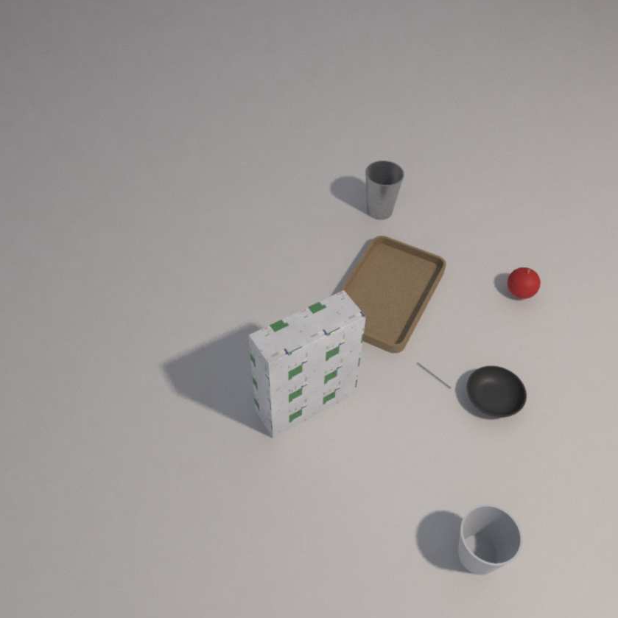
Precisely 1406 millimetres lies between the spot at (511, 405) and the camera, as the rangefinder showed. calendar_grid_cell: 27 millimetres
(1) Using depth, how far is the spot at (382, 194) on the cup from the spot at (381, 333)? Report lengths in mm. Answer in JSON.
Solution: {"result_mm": 381}
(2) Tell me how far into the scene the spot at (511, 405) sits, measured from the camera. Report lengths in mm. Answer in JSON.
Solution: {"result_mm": 1406}
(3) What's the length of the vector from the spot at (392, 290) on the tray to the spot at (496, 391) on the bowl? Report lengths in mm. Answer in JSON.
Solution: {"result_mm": 350}
